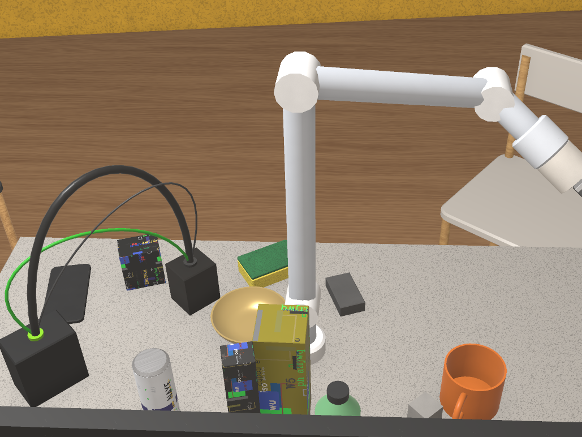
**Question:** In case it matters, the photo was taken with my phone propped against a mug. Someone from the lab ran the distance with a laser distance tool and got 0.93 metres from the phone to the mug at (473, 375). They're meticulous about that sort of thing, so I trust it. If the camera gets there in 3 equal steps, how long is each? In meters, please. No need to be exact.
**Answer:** 0.31 metres.

